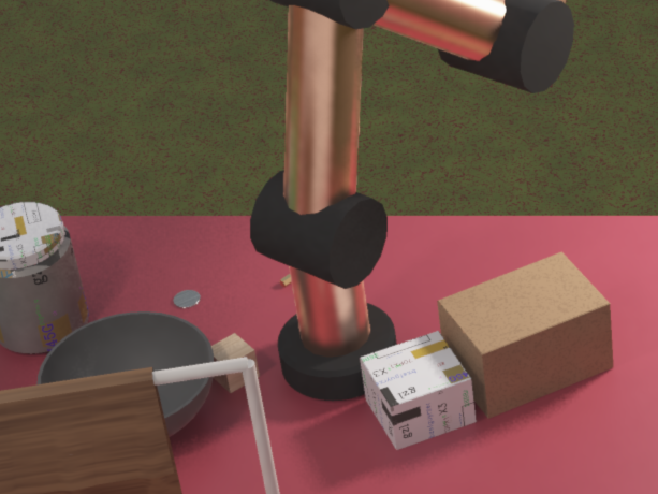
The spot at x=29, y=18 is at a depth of 3.9m.
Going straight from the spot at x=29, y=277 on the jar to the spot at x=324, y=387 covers 0.3m.
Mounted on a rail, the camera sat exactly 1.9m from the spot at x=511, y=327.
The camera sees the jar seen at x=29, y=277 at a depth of 2m.
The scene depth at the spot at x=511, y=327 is 1.9m.
